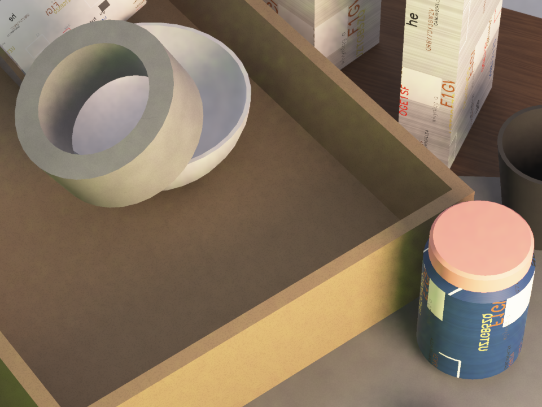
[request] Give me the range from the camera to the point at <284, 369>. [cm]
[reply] Maybe 102 centimeters.
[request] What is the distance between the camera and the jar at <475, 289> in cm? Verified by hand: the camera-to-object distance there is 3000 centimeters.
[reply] Roughly 95.8 centimeters. The 3000 centimeters figure must have the wrong number or unit.
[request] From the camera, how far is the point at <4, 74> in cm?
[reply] It's about 120.6 centimeters away.
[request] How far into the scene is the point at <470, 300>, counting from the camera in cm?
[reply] That's 96.3 centimeters.
